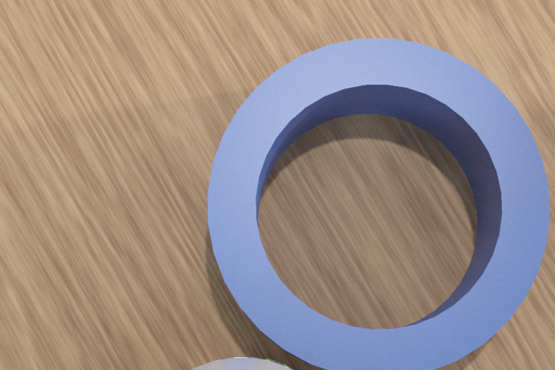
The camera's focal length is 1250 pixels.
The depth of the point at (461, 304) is 15 in.
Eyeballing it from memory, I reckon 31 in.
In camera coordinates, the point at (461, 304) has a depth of 15 in.
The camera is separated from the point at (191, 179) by 17.1 in.
